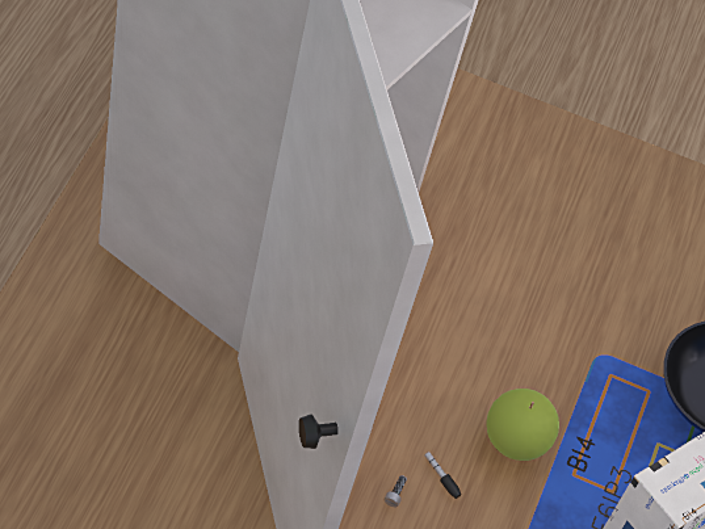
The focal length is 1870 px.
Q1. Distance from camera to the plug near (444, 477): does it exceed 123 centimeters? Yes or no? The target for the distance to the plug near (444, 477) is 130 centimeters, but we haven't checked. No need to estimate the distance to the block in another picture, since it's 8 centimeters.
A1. Yes

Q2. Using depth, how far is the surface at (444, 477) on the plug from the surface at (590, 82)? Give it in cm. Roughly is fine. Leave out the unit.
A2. 149

